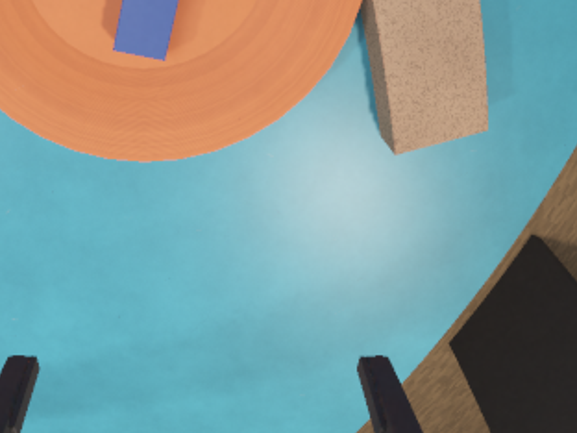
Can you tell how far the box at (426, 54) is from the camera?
287 mm

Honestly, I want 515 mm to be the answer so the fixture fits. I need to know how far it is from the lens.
287 mm

